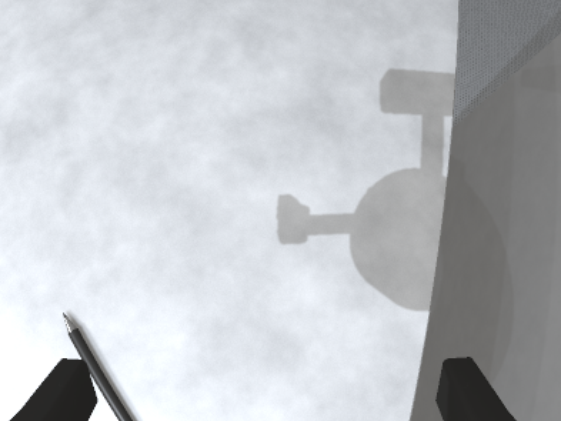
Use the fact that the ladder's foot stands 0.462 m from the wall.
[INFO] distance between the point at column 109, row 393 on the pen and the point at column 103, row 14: 0.352 m.
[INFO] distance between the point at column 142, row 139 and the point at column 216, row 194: 0.083 m.
